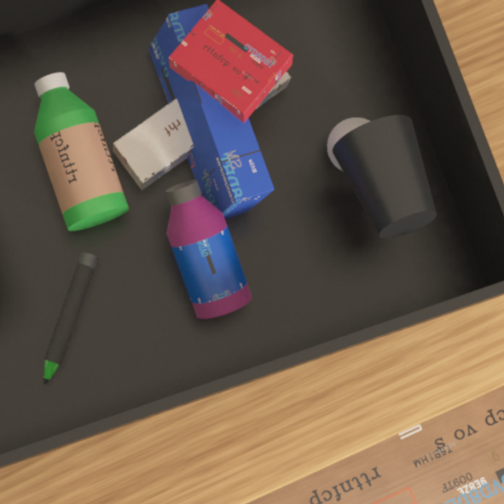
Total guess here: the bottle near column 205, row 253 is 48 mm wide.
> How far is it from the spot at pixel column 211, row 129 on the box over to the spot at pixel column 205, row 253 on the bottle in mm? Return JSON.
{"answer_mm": 111}
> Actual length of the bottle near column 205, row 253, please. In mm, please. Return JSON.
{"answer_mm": 125}
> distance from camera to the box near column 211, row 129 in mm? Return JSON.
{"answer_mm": 1183}
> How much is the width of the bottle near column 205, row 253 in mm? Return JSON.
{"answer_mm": 53}
